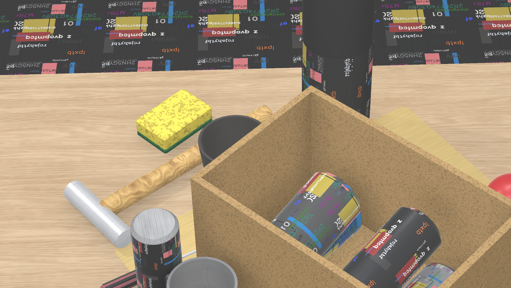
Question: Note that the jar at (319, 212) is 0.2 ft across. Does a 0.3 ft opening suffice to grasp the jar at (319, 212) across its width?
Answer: yes

